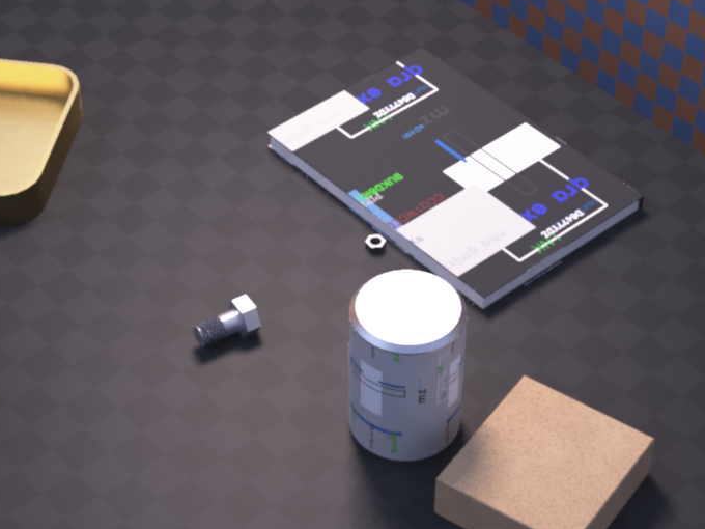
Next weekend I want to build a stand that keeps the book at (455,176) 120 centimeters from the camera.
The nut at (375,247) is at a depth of 135.1 centimeters.
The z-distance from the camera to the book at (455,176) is 139.5 centimeters.
